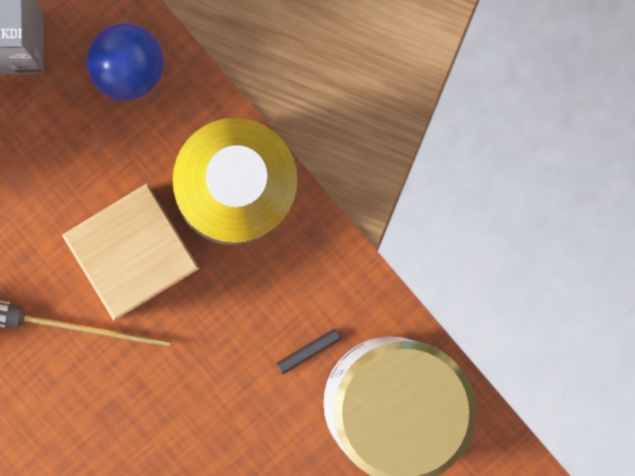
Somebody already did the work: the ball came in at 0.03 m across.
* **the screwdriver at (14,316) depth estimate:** 1.05 m.
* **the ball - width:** 0.03 m.
